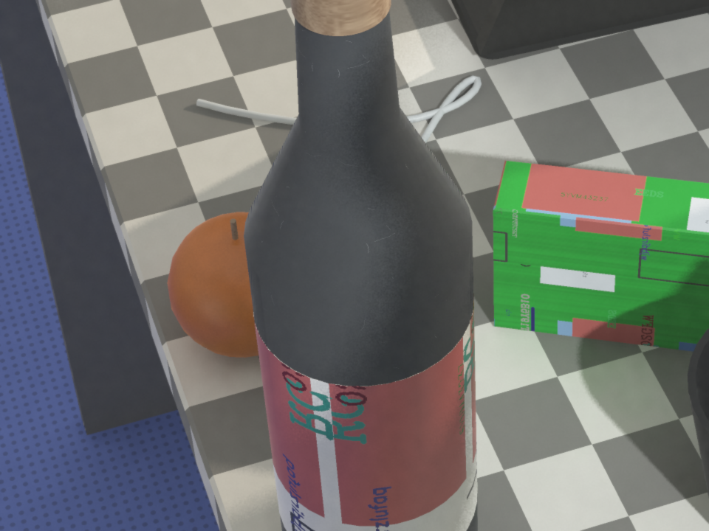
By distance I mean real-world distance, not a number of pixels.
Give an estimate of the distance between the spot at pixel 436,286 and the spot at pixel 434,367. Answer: 38 mm
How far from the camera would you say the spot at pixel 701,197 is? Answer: 883 mm
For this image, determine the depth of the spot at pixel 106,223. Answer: 1648 mm
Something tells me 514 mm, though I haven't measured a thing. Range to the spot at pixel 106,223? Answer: 1648 mm
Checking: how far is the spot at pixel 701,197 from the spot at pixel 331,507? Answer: 214 mm
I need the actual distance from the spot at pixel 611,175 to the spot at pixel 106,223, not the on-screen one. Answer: 809 mm
